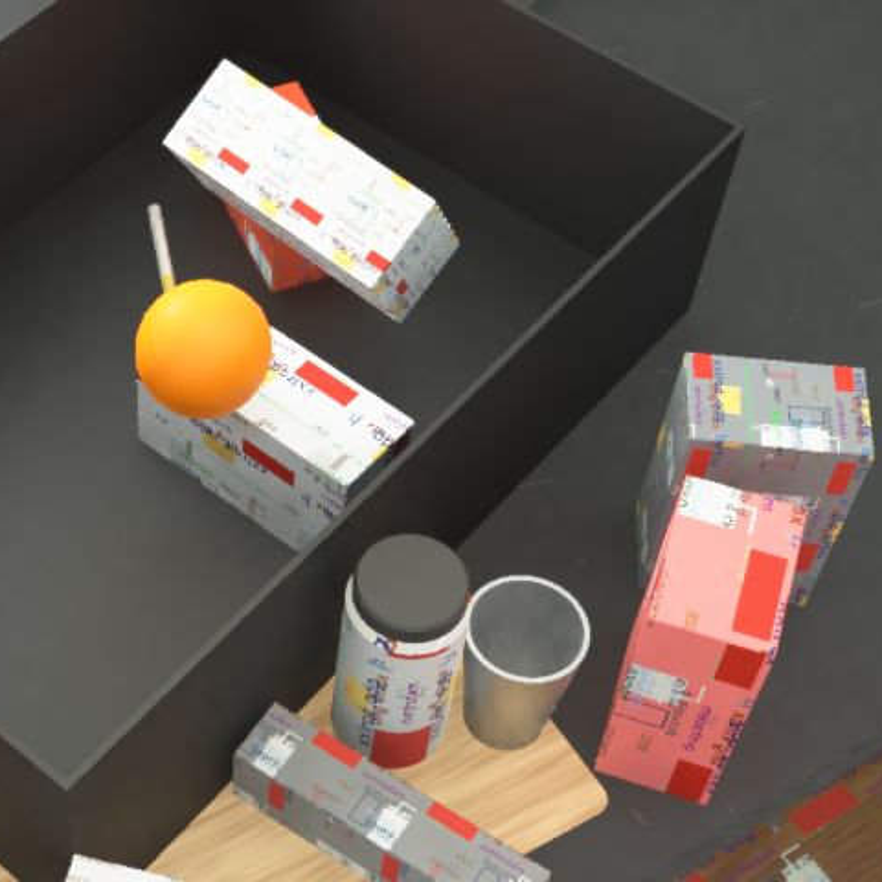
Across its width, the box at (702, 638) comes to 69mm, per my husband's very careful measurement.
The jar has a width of 63mm.
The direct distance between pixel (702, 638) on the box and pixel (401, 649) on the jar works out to 151mm.
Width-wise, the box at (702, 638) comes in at 69mm.
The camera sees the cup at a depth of 1122mm.
